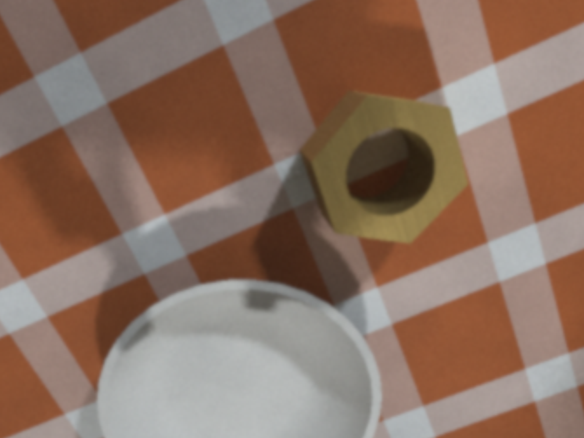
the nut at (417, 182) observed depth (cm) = 15.8
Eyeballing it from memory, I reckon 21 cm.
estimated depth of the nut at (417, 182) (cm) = 15.8
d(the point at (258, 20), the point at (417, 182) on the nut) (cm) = 6.6
